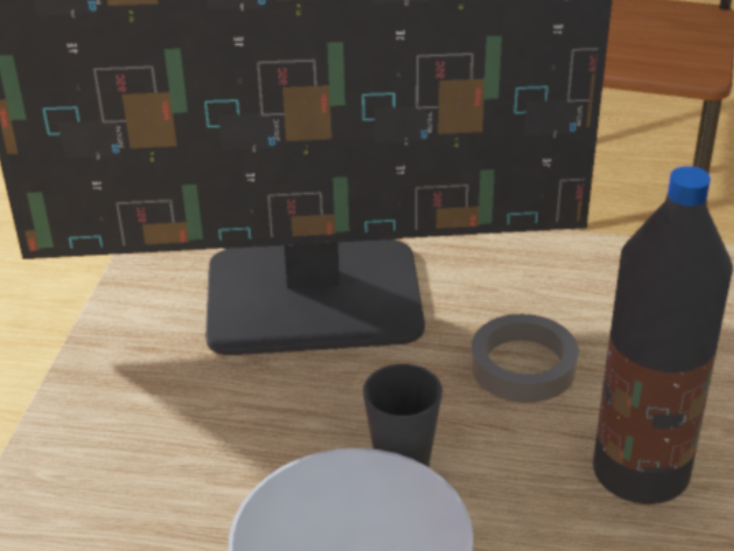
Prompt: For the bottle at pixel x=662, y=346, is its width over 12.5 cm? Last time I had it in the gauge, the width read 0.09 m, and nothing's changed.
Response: no

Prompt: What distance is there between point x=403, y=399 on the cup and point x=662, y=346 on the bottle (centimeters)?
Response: 26.9

